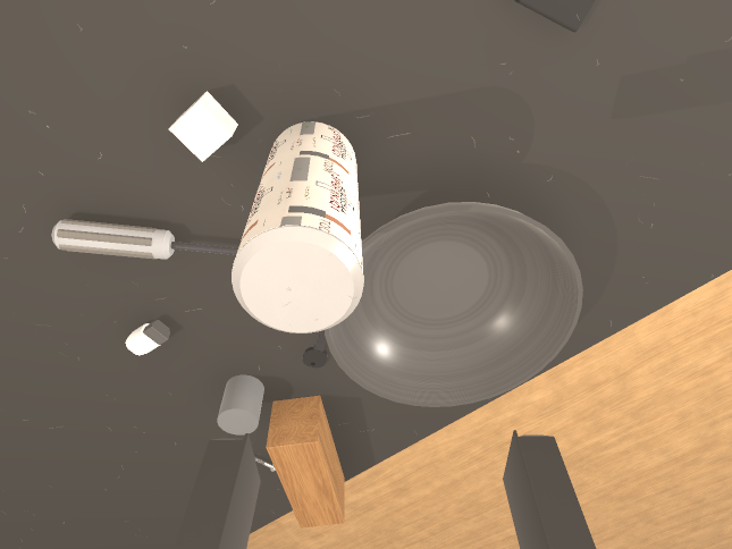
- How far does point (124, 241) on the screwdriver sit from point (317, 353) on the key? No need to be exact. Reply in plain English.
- It's about 16 cm.
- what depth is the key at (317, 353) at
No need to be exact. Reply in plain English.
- 39 cm.
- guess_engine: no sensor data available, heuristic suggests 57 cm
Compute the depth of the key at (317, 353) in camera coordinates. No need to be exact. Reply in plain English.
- Close to 39 cm.
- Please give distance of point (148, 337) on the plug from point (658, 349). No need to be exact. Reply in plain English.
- ~133 cm
